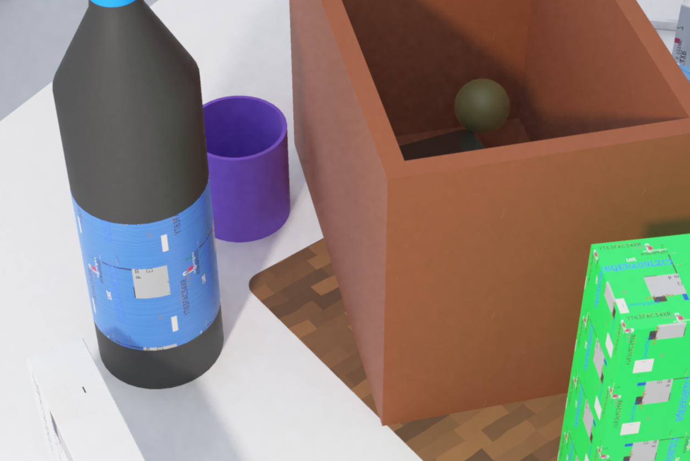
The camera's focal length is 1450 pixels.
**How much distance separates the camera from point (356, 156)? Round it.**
91 cm.

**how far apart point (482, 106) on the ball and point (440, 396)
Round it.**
25 cm.

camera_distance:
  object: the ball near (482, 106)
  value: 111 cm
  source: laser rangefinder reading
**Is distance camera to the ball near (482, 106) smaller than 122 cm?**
Yes.

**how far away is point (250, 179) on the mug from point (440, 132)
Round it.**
20 cm.

